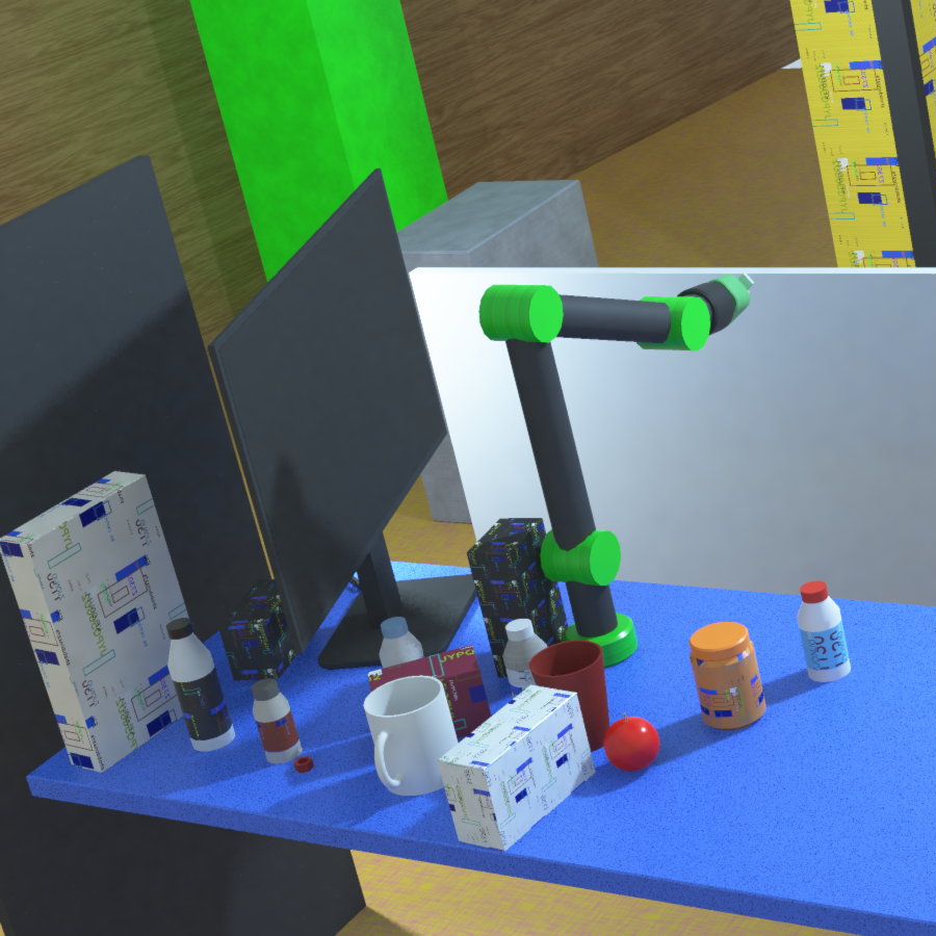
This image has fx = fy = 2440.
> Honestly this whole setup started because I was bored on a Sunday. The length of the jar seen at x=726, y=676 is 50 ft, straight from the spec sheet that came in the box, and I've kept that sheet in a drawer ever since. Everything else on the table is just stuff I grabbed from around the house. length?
About 0.4 ft, going by the photo. Is 50 ft a typo?
